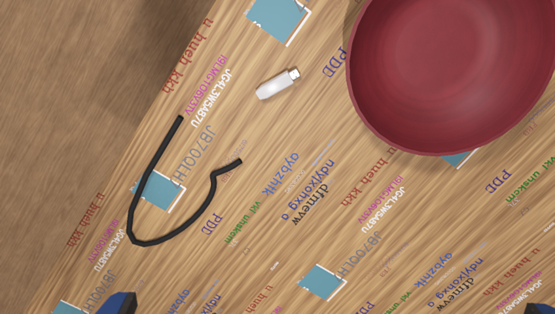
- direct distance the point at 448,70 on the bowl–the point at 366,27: 8.3 centimetres
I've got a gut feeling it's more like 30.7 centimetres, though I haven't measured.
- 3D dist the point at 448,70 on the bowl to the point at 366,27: 8.3 centimetres
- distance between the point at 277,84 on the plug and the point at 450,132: 14.5 centimetres
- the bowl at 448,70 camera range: 35.8 centimetres
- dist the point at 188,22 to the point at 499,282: 94.6 centimetres
